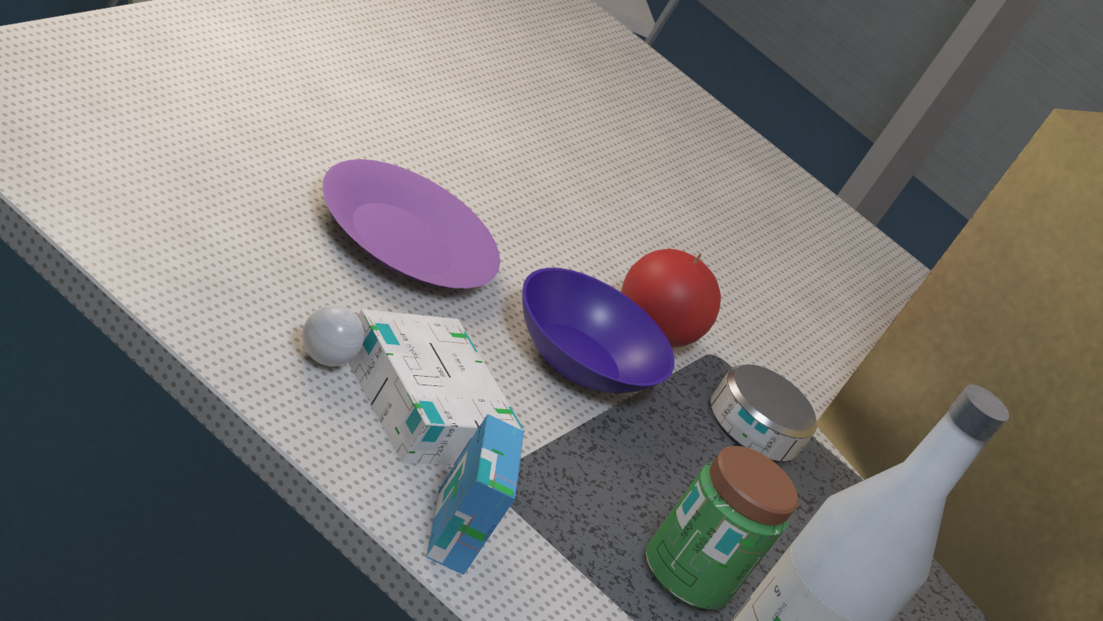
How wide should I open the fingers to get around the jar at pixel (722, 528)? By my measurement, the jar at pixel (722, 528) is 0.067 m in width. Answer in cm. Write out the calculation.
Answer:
Actual size ≈ 6.7 cm (as stated)
Answer: 6.7 cm
